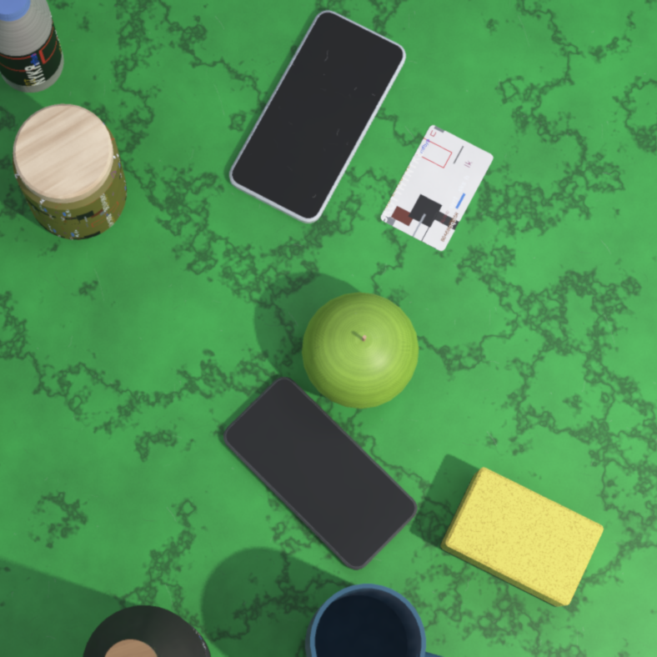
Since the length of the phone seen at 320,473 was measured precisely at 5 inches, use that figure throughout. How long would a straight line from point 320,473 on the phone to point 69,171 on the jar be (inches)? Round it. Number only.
10
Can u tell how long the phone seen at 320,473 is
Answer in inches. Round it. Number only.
5
